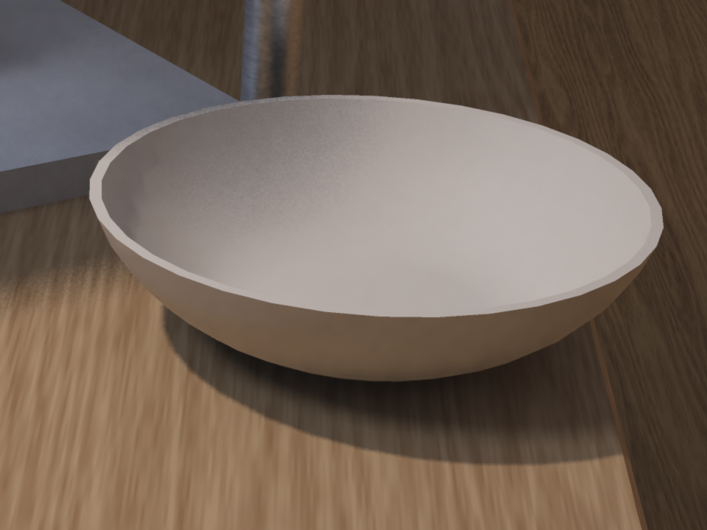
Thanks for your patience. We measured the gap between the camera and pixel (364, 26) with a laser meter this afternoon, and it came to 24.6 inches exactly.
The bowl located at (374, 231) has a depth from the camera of 19.1 inches.
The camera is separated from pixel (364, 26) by 24.6 inches.
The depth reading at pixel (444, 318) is 15.6 inches.
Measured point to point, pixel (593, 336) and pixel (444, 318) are 2.7 inches apart.
